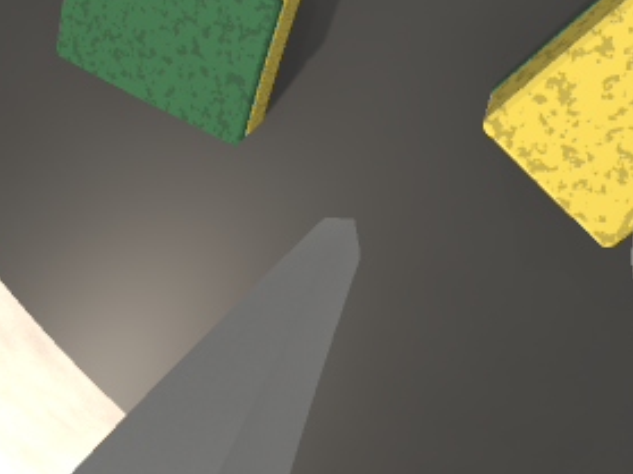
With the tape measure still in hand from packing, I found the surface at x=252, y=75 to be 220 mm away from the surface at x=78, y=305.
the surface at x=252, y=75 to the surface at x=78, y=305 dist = 220 mm
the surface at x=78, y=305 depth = 381 mm
